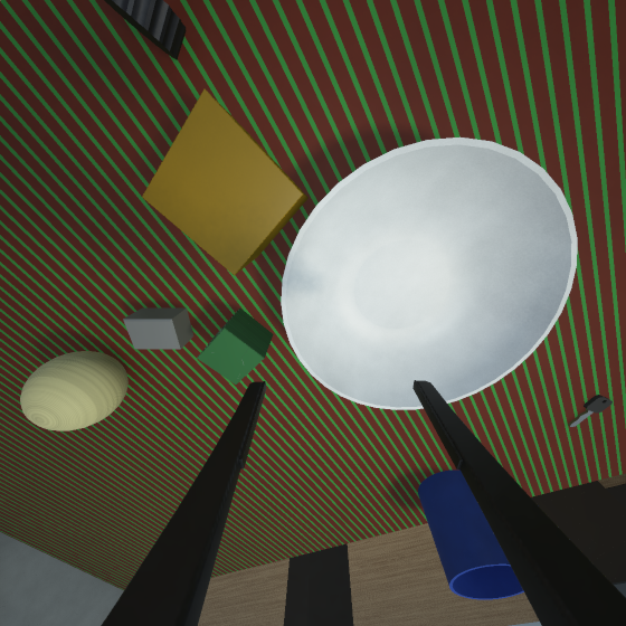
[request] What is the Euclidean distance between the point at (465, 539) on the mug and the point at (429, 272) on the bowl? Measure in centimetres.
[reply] 27.3
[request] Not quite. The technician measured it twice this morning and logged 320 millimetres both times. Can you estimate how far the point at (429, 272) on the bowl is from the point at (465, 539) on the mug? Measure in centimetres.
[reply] 32
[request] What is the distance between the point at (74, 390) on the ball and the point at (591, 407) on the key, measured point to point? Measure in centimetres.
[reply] 55.8
